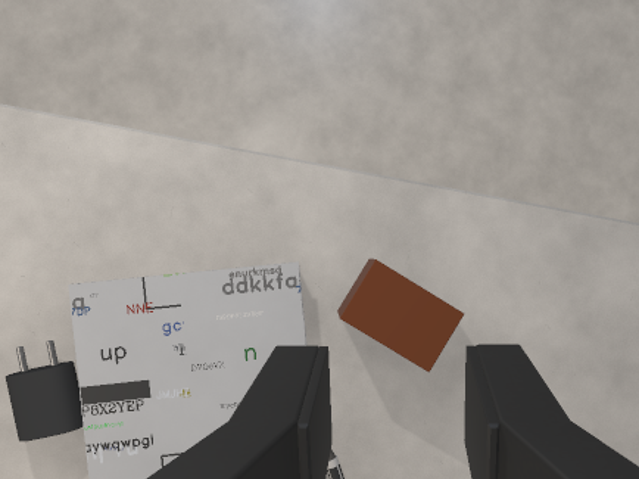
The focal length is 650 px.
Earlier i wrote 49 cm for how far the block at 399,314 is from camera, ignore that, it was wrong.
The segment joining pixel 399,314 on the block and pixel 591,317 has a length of 15.2 cm.
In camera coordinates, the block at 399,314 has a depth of 38.9 cm.
